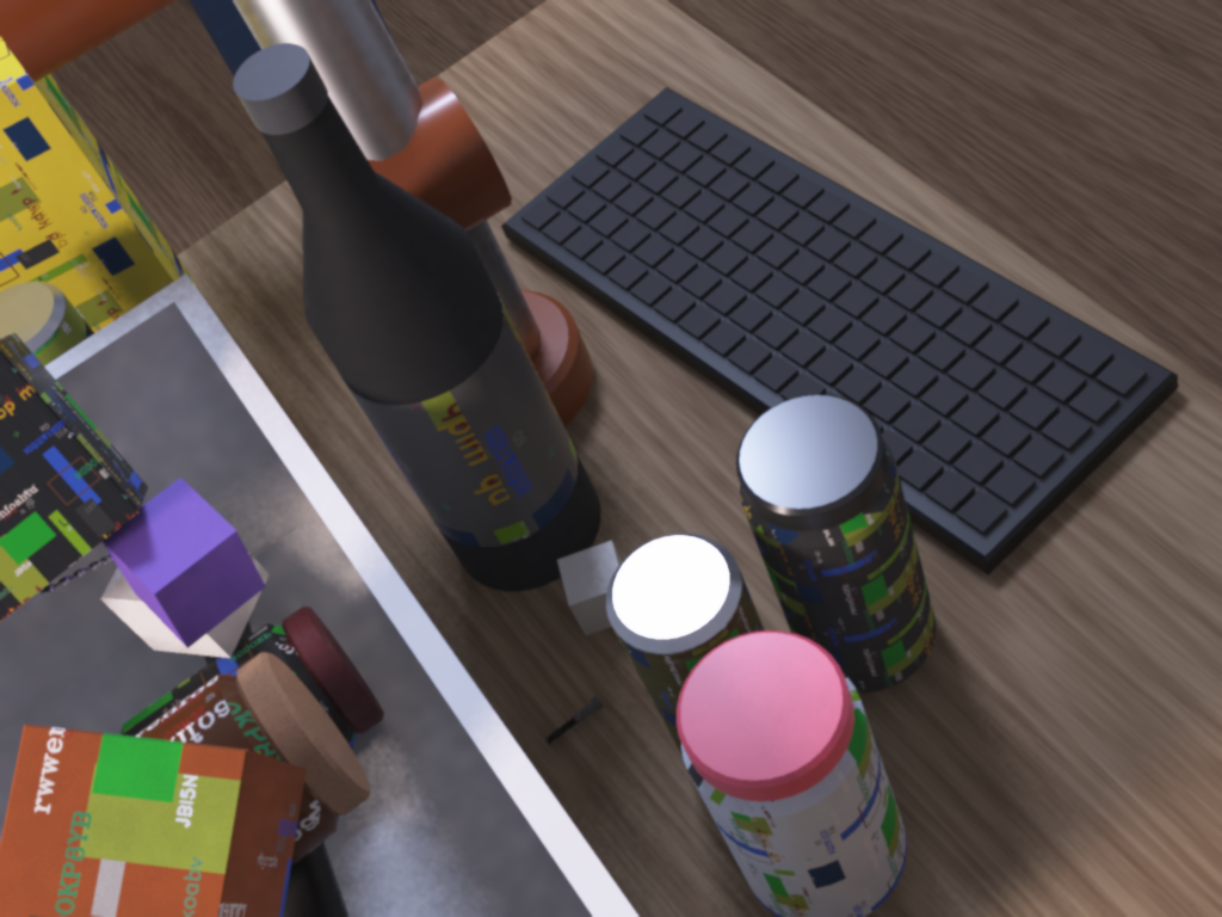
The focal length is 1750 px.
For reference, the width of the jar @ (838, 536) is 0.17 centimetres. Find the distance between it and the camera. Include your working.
0.17 centimetres can't be right, so I'll go by the picture.
True span ≈ 6.0 cm
Opposite edges: (764, 563), (911, 525)
Span in pixels = sqrt((911 - 764)^2 + (563 - 525)^2) = 152 px
Distance from the camera = focal length * true span / span in pixels = 1750 * 6.0 / 152 = 69.1 cm
